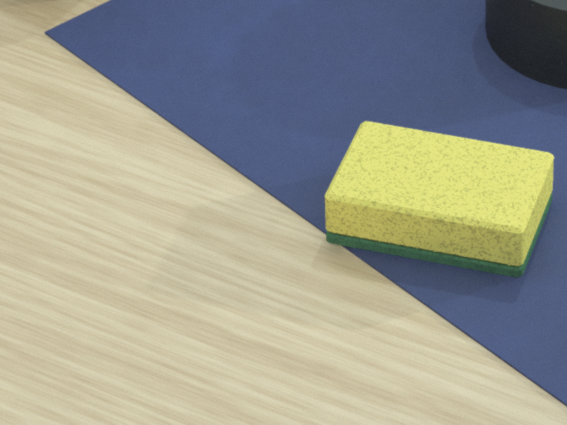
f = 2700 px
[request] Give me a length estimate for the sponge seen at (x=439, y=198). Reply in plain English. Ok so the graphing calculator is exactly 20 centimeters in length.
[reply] Along its longest axis, the sponge seen at (x=439, y=198) measures 10 centimeters.
